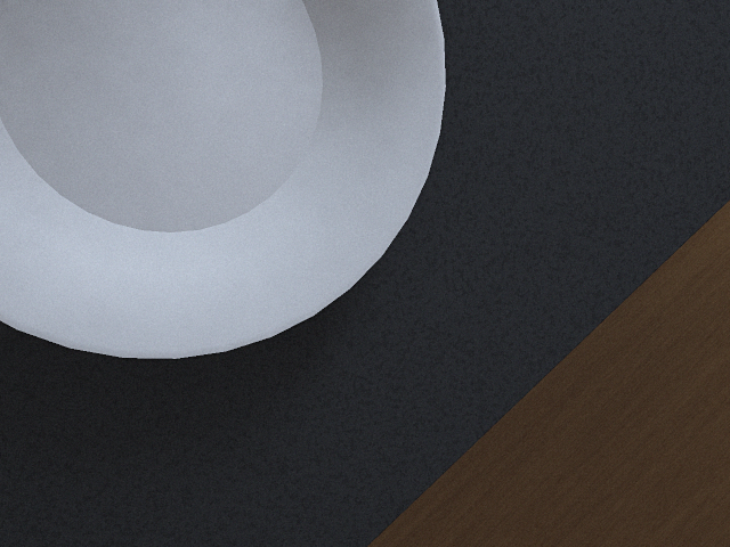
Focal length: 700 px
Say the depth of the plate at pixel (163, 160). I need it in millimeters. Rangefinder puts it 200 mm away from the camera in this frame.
200 mm

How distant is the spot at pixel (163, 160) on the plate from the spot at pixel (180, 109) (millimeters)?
~15 mm

